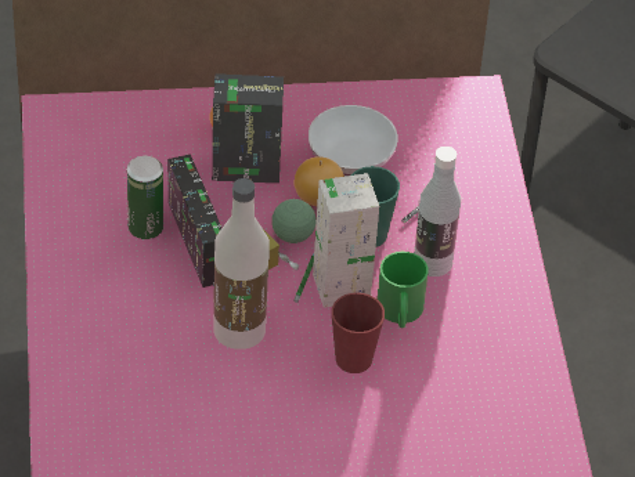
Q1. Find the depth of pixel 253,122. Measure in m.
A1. 3.39 metres.

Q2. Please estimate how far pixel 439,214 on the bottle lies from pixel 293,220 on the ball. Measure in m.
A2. 0.23 metres.

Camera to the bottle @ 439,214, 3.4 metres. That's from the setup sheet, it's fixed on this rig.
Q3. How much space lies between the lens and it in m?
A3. 3.4 metres.

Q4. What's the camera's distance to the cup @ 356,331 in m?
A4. 3.38 metres.

